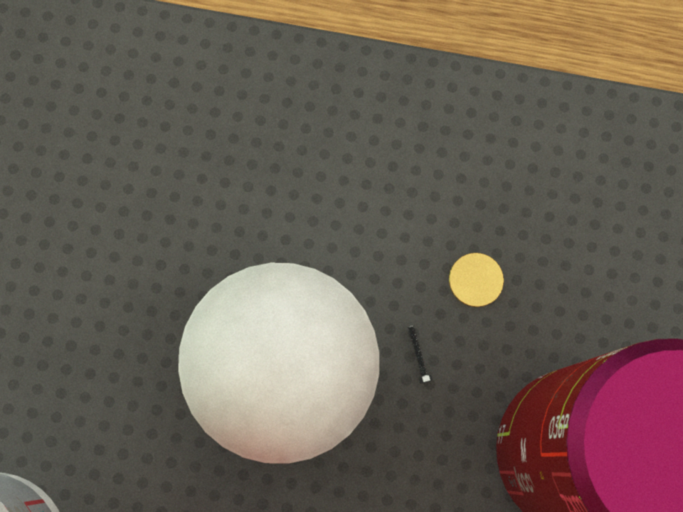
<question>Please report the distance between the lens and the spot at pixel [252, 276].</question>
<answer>16.2 inches or so.</answer>
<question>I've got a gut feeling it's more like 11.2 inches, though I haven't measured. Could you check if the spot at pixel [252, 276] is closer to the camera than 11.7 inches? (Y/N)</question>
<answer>N</answer>
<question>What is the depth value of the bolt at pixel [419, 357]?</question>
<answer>That's 18.3 inches.</answer>
